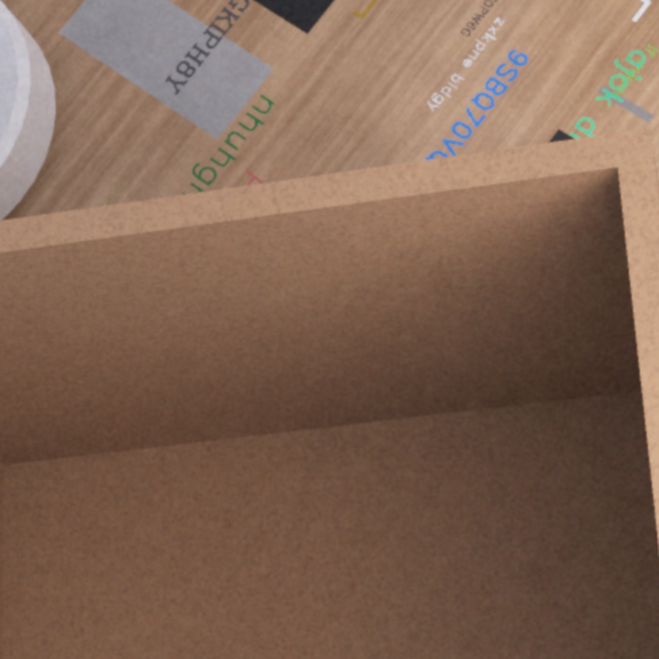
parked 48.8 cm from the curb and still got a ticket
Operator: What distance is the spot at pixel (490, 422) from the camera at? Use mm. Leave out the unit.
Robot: 652
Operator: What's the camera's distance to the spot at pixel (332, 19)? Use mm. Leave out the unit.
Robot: 732
